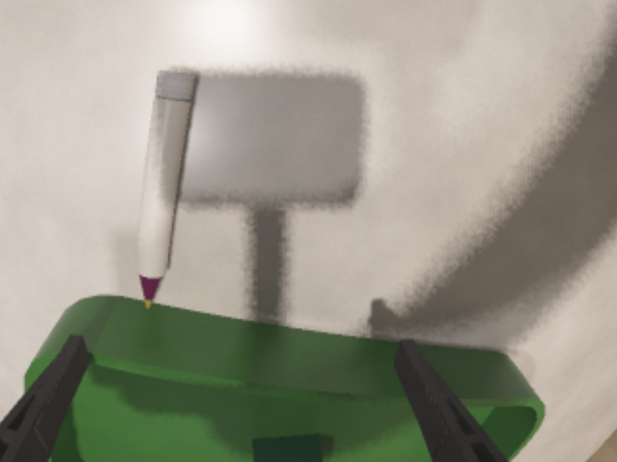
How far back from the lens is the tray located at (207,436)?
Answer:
about 19.1 centimeters
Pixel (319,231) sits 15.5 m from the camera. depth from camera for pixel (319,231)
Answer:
That 15.5 m doesn't fit this picture. I'd estimate 15.5 centimeters.
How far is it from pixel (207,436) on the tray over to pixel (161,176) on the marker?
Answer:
about 15.2 centimeters
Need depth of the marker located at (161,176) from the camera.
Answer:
about 12.4 centimeters
